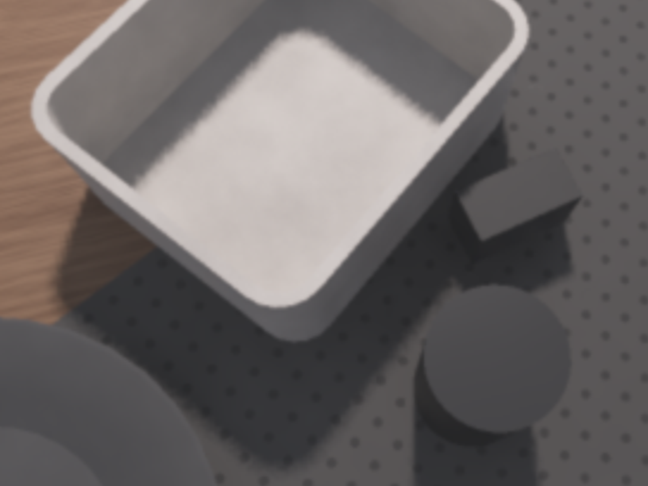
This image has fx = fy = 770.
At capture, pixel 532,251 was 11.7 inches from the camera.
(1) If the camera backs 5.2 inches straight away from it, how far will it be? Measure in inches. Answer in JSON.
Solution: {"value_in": 16.9}
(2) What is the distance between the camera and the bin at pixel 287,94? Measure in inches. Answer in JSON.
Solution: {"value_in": 12.7}
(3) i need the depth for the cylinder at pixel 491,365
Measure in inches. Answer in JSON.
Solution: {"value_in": 8.6}
